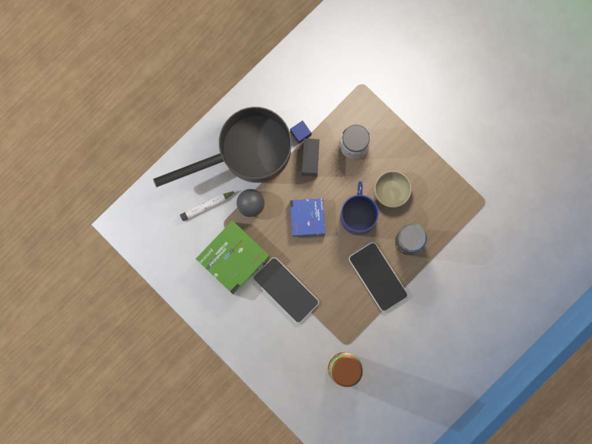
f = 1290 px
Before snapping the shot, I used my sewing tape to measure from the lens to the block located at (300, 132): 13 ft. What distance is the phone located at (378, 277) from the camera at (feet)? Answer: Along the camera's viewing axis, the phone located at (378, 277) is 13 ft out.
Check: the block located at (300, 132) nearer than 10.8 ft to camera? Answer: no
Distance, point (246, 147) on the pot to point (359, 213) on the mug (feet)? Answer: From point (246, 147) on the pot to point (359, 213) on the mug it is 1.3 ft.
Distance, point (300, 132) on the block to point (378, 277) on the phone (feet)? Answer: As the crow flies, point (300, 132) on the block to point (378, 277) on the phone is 1.7 ft.
